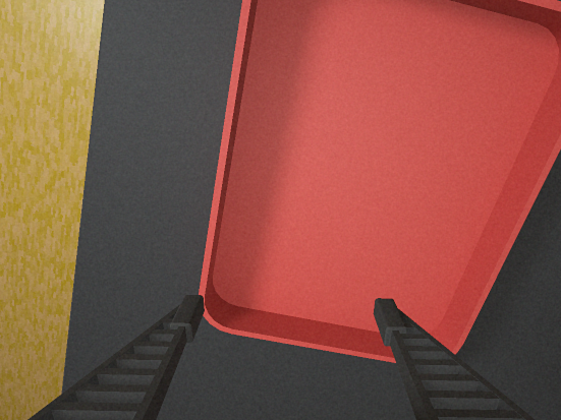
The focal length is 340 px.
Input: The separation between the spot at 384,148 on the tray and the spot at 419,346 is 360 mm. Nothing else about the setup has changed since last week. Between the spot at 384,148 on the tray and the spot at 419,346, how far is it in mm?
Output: 360 millimeters
